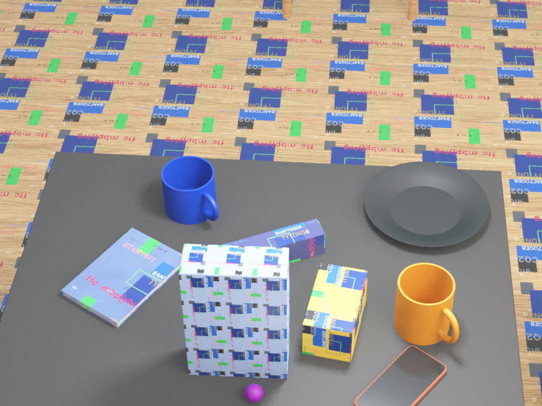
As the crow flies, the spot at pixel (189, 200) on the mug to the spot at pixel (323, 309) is 0.33 meters.
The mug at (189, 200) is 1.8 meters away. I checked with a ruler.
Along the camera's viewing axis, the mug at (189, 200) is 1.8 meters out.
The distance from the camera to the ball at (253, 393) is 1.56 meters.
